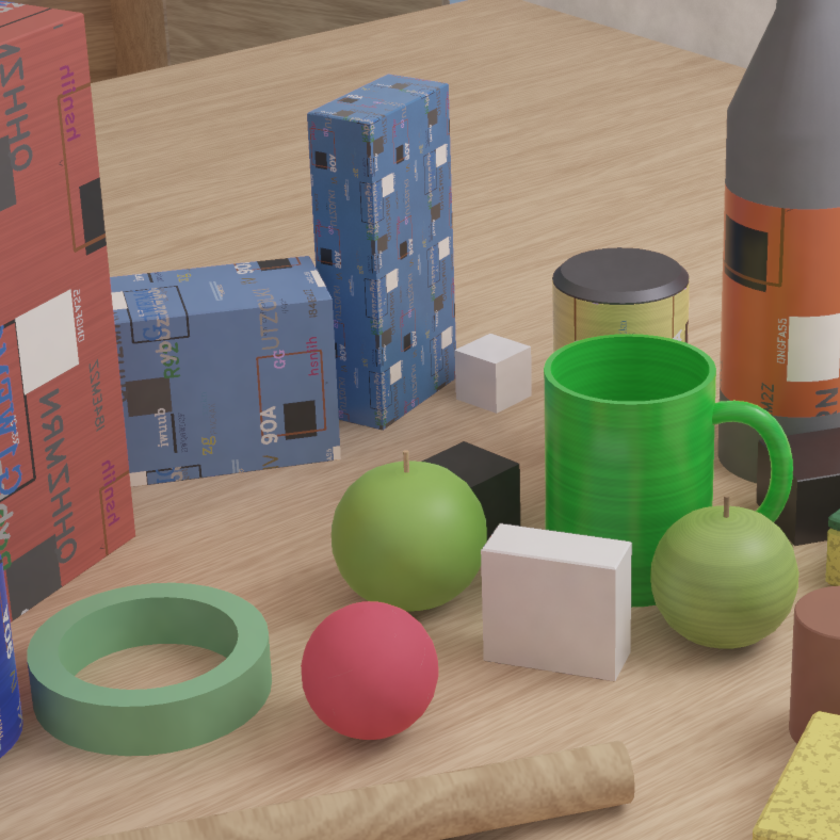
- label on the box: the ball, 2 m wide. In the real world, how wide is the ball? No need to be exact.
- It looks closer to 2 inches, so I'd double-check that 2 m.
